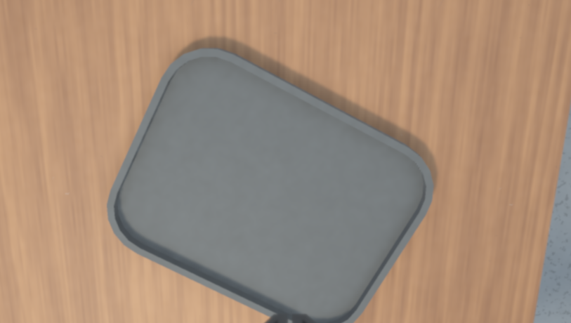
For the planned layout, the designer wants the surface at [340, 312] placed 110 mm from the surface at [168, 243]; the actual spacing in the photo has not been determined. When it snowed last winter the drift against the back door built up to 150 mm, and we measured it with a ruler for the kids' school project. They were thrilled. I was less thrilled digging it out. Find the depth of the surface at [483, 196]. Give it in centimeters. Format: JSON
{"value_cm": 34}
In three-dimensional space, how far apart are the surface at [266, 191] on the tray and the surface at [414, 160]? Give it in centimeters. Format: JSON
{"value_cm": 10}
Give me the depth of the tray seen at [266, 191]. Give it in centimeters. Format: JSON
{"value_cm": 34}
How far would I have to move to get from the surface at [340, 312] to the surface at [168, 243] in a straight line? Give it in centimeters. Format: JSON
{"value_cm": 13.4}
